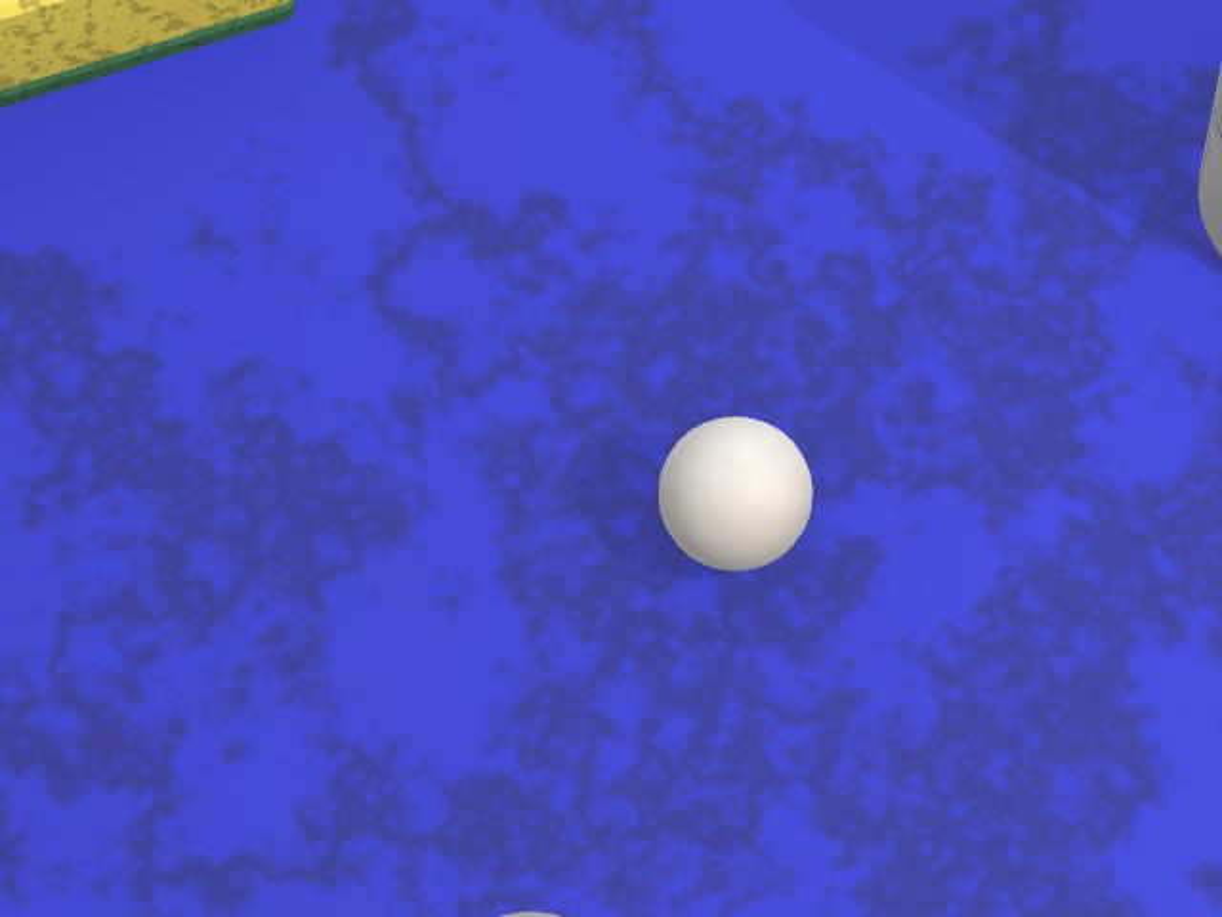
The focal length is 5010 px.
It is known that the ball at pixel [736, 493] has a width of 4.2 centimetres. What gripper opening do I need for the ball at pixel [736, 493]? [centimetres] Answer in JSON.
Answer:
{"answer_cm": 4.2}
